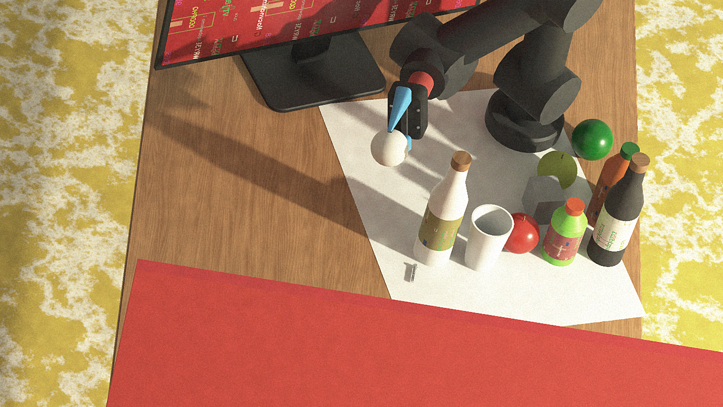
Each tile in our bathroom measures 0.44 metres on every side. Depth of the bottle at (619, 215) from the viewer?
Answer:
4.86 metres
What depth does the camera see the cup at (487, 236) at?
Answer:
4.82 metres
